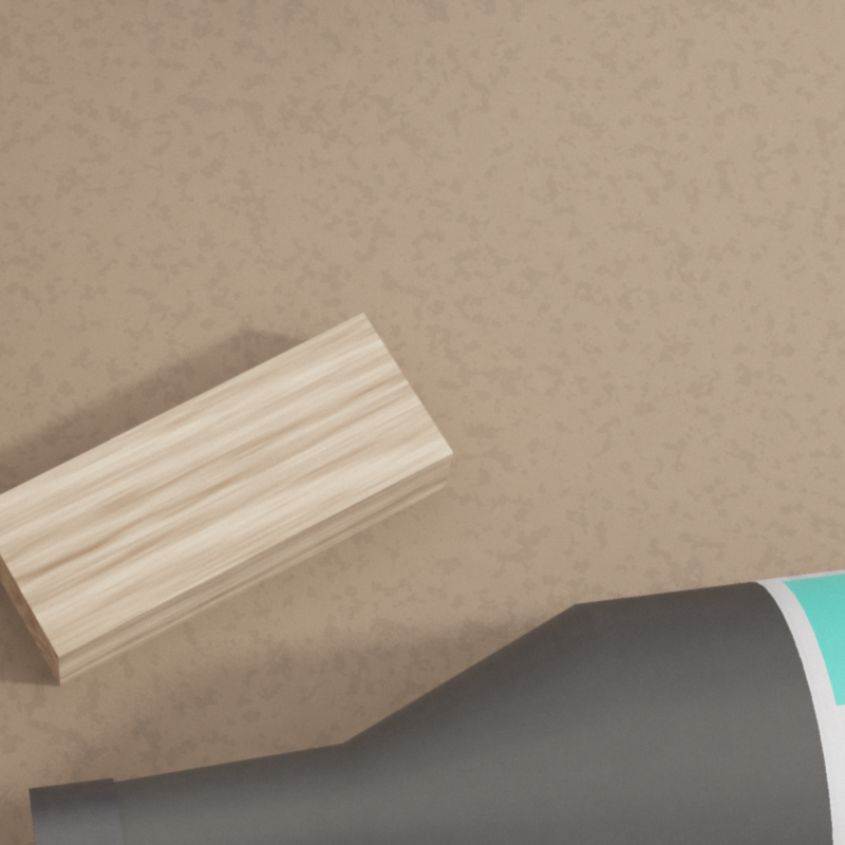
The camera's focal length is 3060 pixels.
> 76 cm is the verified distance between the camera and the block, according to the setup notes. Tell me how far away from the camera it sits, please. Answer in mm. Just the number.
760
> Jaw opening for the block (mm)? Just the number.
49
